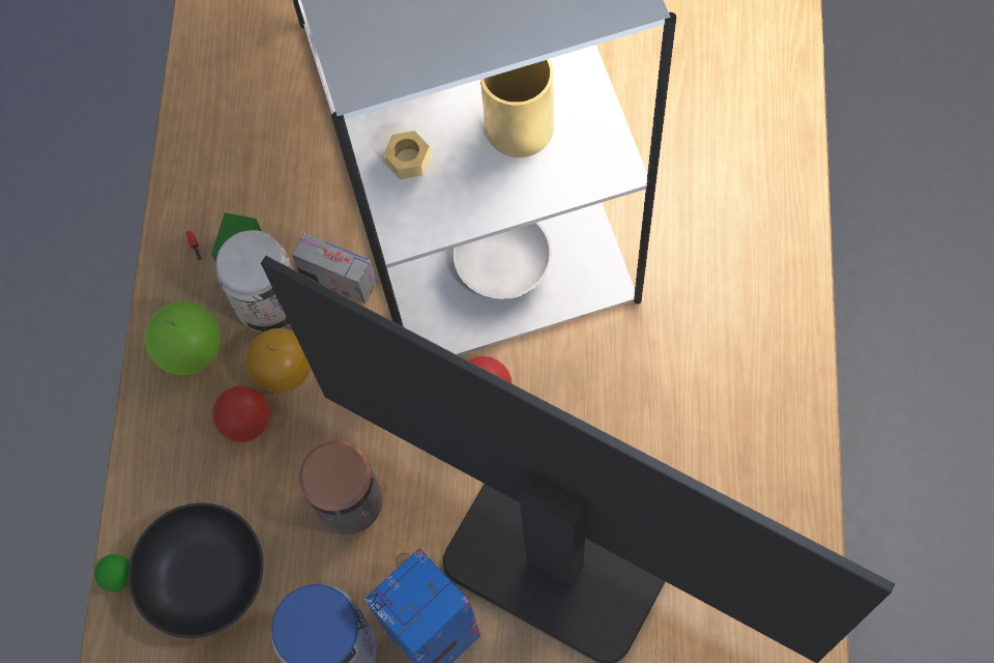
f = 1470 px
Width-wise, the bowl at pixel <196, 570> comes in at 0.5 ft.
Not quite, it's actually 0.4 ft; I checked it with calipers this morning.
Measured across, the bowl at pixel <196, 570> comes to 0.4 ft.
